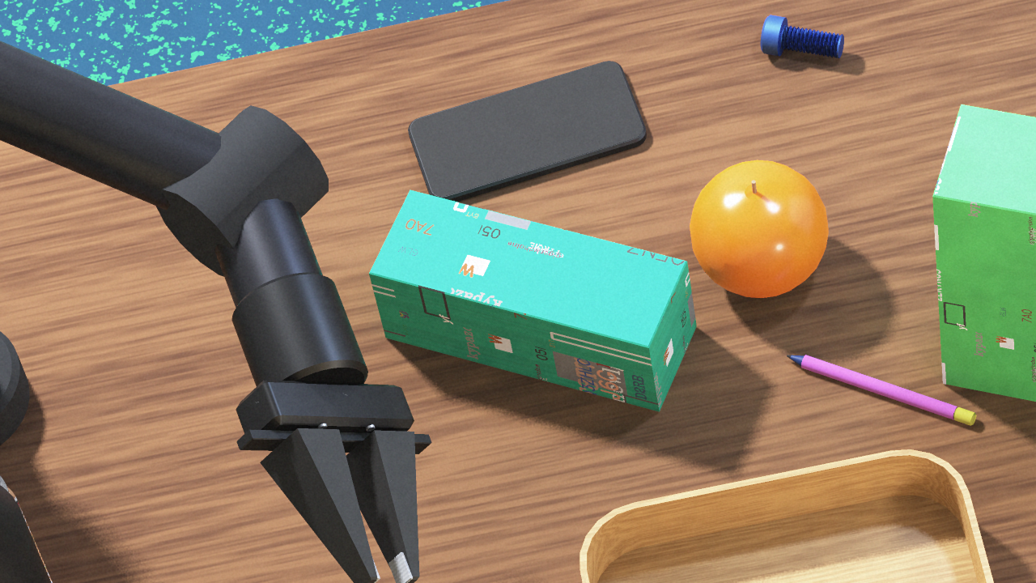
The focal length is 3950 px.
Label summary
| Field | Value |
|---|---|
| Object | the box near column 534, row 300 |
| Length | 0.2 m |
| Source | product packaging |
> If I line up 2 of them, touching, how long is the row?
0.4 m
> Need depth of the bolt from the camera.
2.56 m
